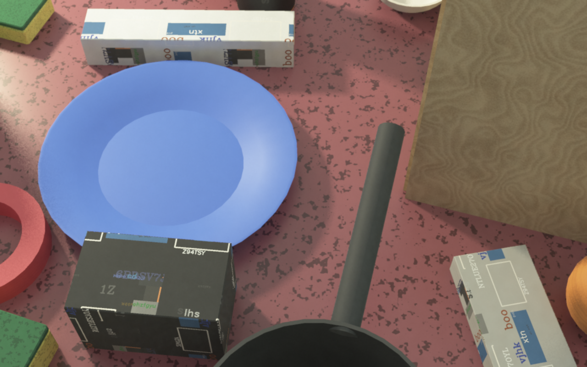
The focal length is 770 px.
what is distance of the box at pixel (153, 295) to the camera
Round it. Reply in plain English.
It's roughly 0.58 metres from the lens.
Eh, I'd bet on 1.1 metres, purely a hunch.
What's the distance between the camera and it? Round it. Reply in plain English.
It's about 0.58 metres away.
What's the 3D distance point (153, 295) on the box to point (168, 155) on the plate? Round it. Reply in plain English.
It's about 0.2 metres.
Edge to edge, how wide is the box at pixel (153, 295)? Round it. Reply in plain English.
The box at pixel (153, 295): about 0.13 metres.
